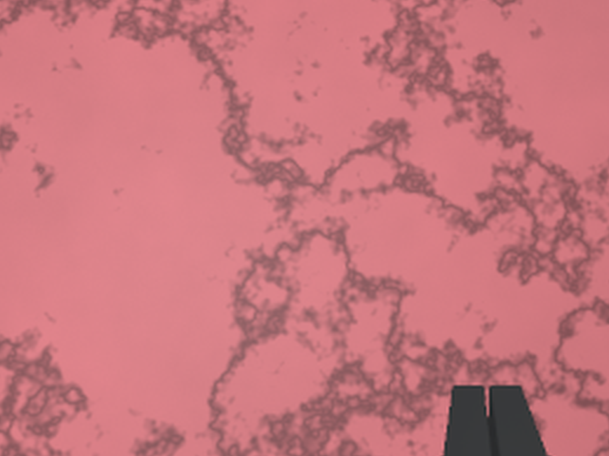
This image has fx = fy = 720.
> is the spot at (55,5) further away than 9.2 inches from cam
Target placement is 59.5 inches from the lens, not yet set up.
Yes.
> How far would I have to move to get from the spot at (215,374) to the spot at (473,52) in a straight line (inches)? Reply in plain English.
roughly 6.7 inches
